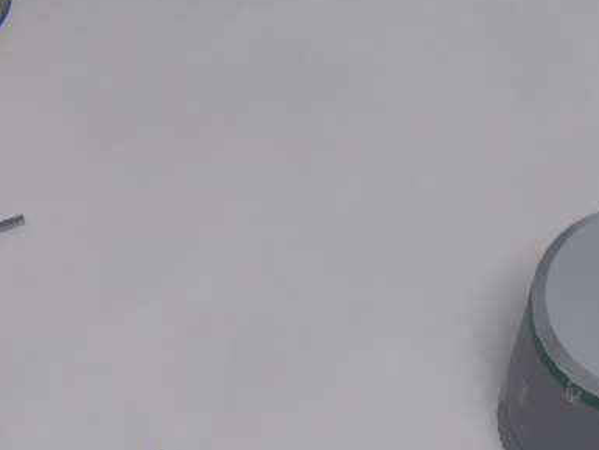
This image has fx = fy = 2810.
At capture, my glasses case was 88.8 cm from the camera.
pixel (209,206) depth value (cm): 107.5
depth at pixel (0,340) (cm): 104.6
